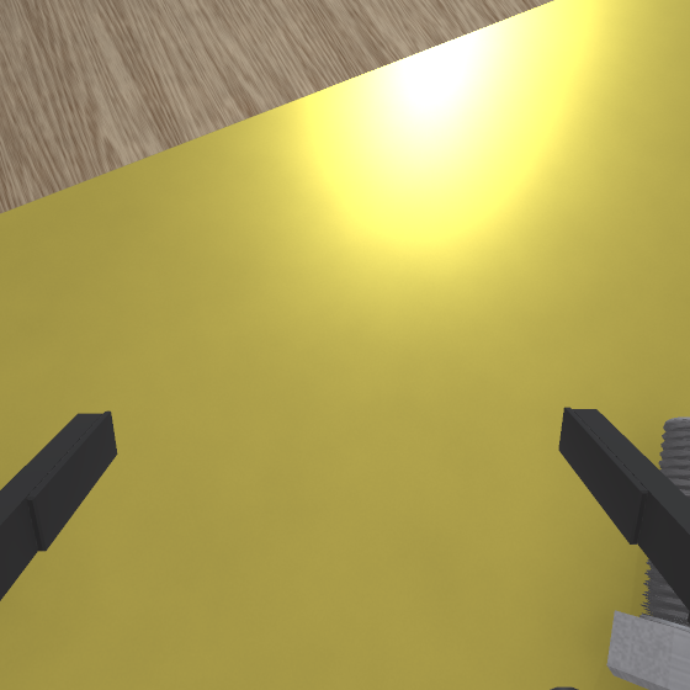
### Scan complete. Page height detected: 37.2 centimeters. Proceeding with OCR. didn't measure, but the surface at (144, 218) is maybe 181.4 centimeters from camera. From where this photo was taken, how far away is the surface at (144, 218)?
23 centimeters

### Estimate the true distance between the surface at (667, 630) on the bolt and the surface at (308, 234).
17.7 centimeters

